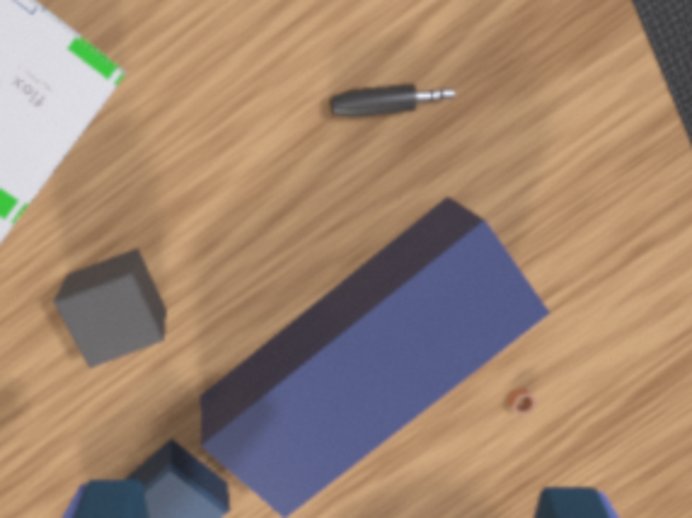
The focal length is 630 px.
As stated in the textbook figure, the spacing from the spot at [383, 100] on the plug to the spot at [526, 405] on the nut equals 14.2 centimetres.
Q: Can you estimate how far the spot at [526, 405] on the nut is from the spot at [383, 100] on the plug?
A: 14.2 centimetres
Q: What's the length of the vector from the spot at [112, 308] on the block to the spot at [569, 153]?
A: 16.7 centimetres
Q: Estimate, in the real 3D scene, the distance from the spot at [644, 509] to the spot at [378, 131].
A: 22.5 centimetres
